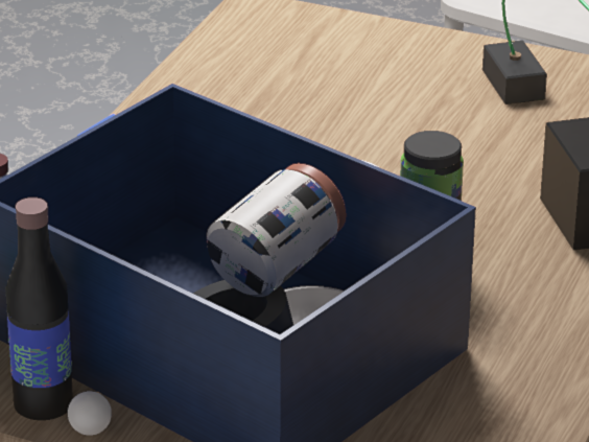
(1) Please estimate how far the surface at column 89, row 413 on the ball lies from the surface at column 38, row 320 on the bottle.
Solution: 0.1 meters
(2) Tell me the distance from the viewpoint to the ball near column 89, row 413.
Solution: 2.29 meters
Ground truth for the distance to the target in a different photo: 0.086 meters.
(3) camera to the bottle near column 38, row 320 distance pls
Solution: 2.28 meters
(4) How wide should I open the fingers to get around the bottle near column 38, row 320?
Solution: 0.06 meters
